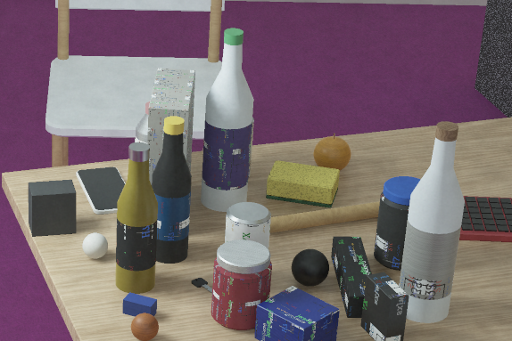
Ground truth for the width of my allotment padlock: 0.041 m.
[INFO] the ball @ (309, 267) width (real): 0.05 m
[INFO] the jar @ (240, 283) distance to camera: 2.27 m
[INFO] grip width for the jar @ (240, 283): 0.08 m
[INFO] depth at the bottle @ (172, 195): 2.42 m
